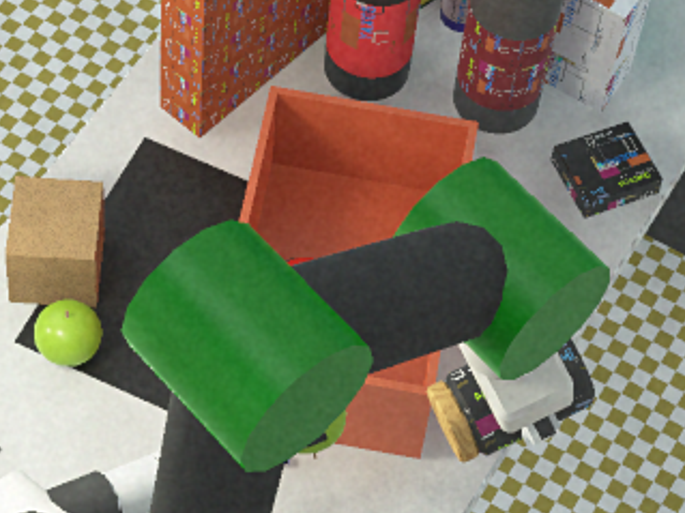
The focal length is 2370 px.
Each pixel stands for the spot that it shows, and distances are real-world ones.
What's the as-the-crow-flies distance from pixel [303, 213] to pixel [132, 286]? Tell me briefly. 0.6ft
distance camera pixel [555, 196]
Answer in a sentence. That's 7.7ft.
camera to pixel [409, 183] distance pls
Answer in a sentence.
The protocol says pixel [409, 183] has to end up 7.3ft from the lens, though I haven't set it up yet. Its depth is about 7.6ft.
